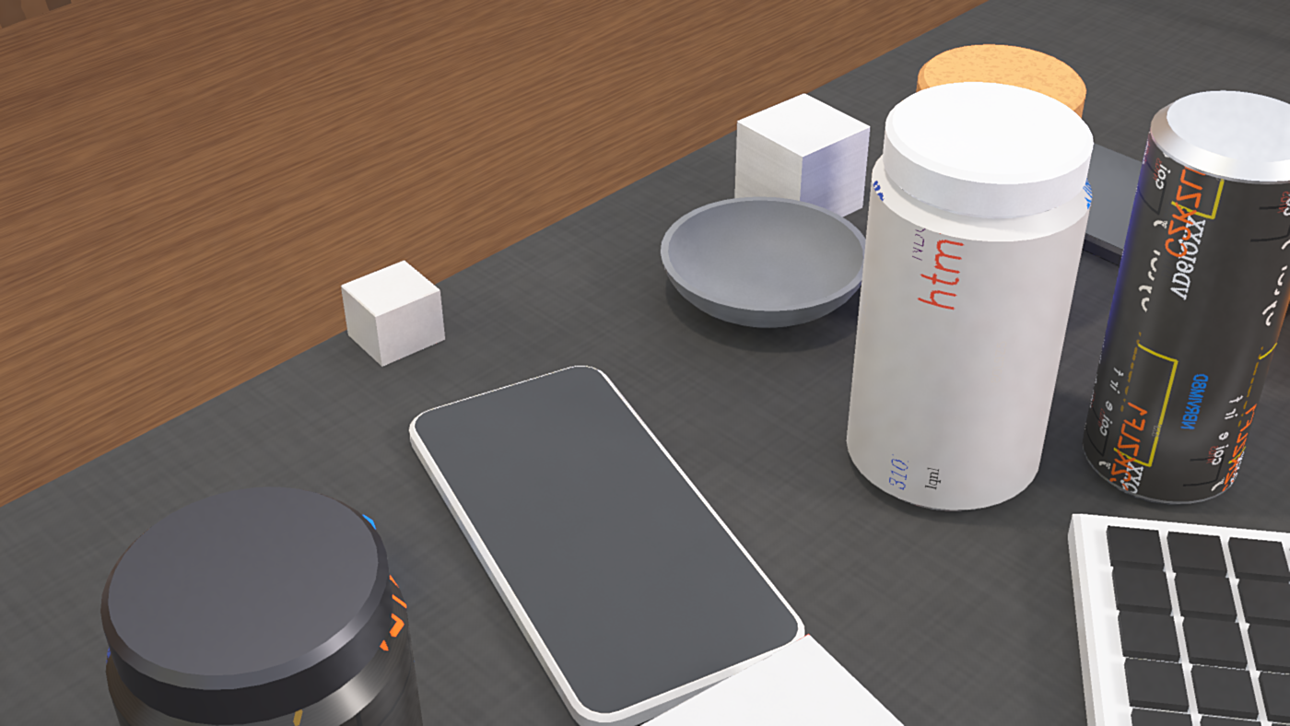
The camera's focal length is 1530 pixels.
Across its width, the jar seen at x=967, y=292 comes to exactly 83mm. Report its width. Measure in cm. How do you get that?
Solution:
Real span = 8.3 cm, as given
There's nothing to calculate: the width is 8.3 cm.
